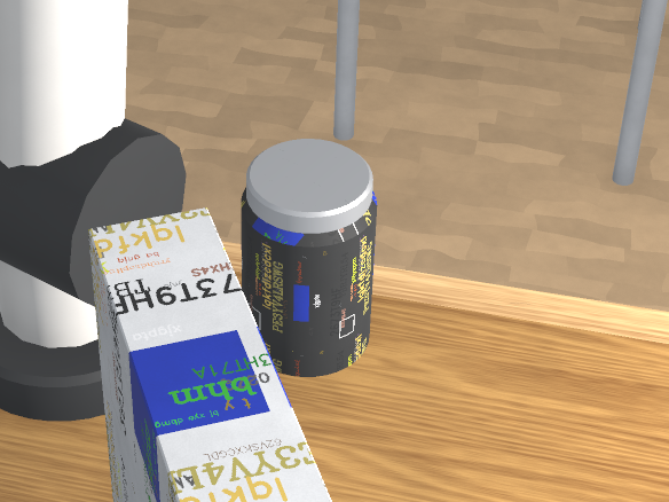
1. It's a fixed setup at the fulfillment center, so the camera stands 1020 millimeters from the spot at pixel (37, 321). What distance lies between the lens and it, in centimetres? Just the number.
102
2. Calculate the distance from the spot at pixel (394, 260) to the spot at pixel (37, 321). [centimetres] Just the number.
131.8
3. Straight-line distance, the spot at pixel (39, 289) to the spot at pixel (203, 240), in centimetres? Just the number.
19.9
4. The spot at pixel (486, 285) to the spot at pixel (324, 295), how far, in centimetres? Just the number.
17.7
